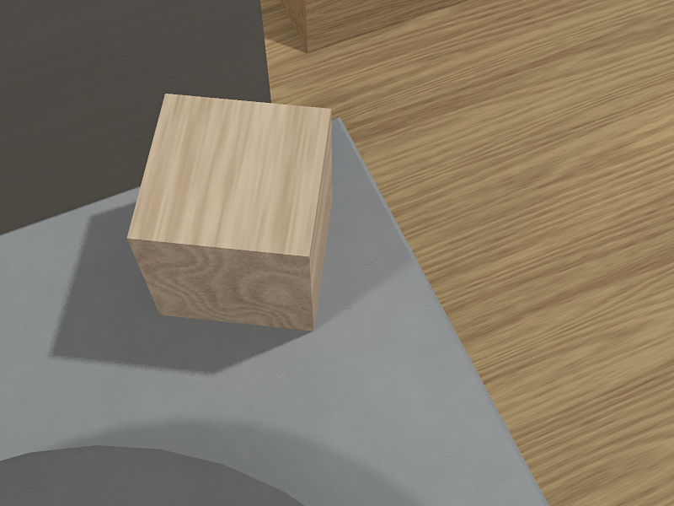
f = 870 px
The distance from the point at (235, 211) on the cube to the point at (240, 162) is 2 centimetres.
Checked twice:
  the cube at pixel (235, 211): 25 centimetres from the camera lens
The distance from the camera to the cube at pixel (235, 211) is 25 centimetres.
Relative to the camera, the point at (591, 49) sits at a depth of 133 centimetres.
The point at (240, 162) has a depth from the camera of 26 centimetres.
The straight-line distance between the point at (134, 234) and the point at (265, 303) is 5 centimetres.
